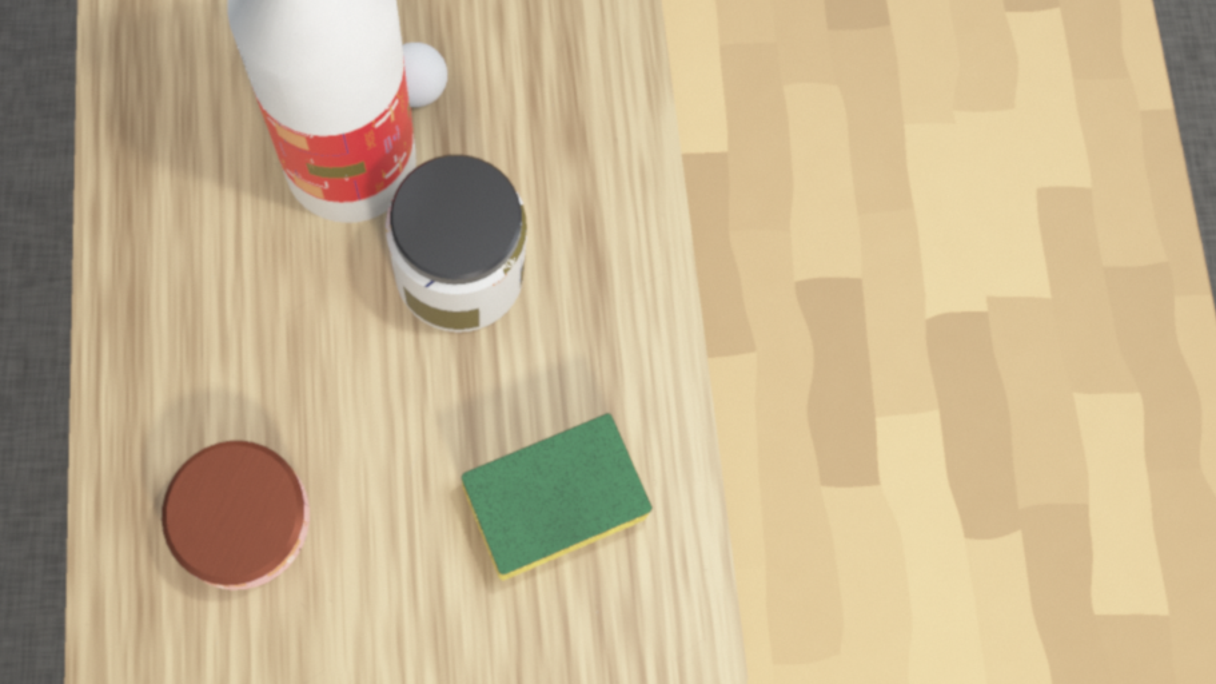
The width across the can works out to 8.4cm.
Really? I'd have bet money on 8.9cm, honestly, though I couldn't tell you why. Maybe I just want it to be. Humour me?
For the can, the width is 8.4cm.
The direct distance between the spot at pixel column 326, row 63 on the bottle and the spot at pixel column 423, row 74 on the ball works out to 22cm.
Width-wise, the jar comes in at 7.8cm.
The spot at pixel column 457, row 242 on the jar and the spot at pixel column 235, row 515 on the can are 21cm apart.
